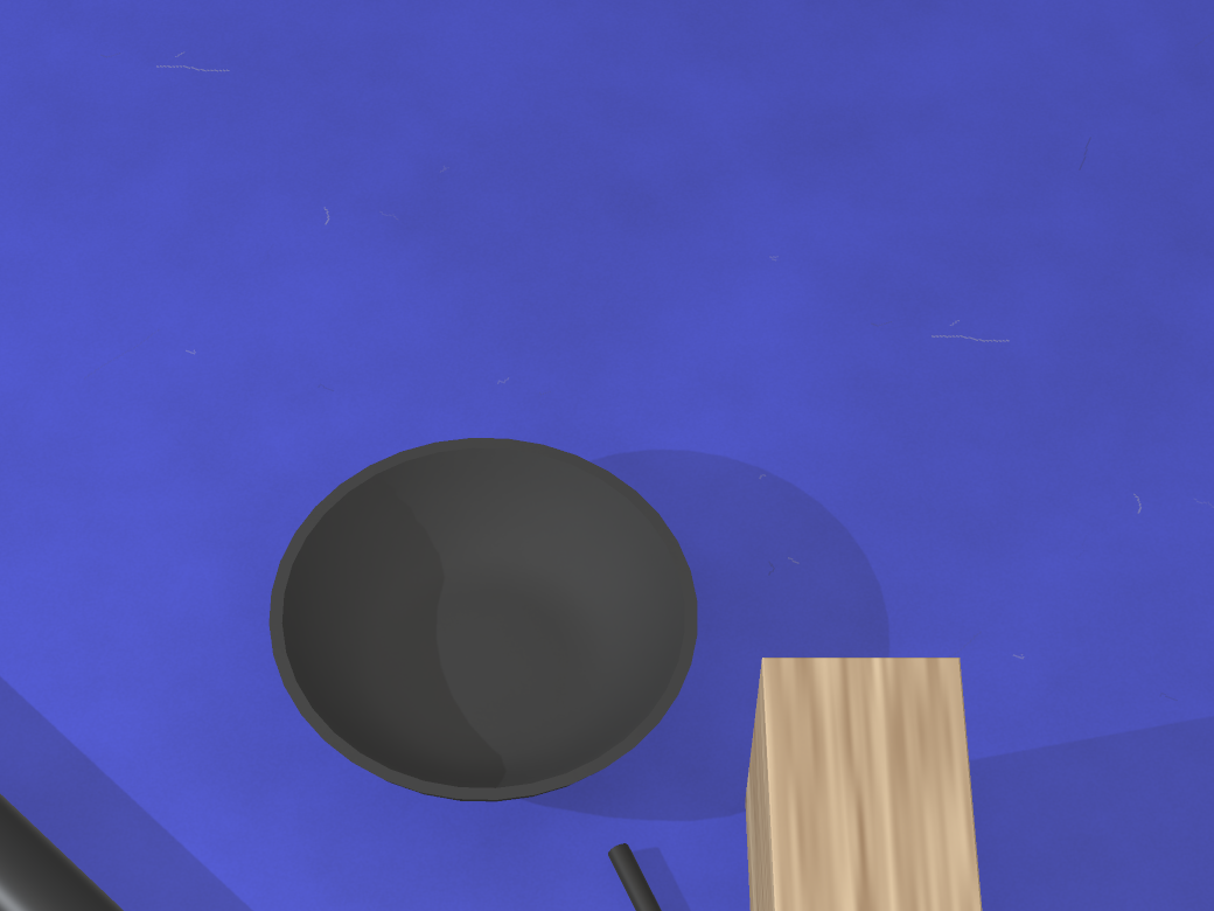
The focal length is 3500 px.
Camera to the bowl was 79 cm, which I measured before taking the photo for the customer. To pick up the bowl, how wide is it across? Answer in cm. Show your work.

Distance: about 79.0 cm, as given
Opposite edges: (270, 619), (697, 619)
Apparent size = 697 - 270 = 427 px
Actual size = distance * apparent size / focal length = 79.0 * 427 / 3500 = 9.6 cm
